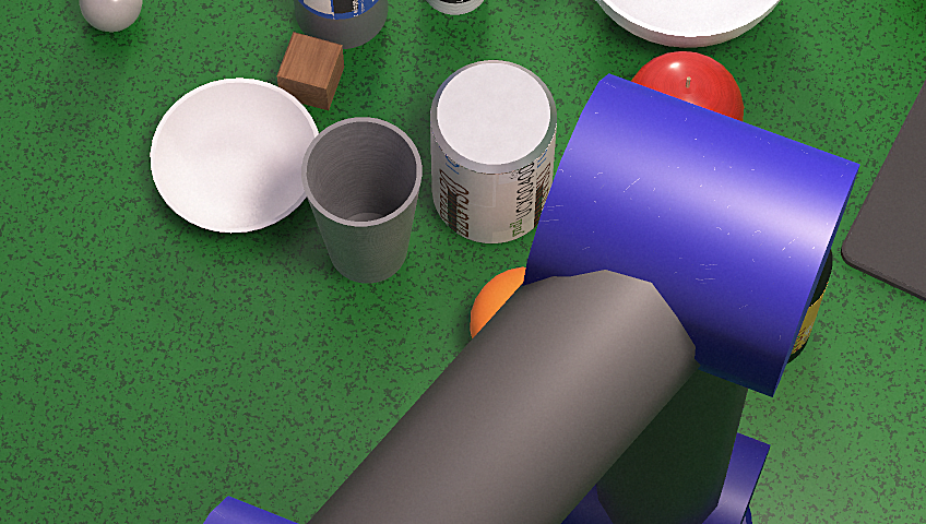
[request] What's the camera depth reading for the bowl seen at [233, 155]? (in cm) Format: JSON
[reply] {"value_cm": 159}
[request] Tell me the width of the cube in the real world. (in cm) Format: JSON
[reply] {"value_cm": 4}
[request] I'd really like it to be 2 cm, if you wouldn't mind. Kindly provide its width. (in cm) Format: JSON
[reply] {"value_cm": 4}
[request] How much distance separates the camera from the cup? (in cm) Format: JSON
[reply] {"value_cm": 155}
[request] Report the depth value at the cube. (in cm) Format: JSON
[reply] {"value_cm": 159}
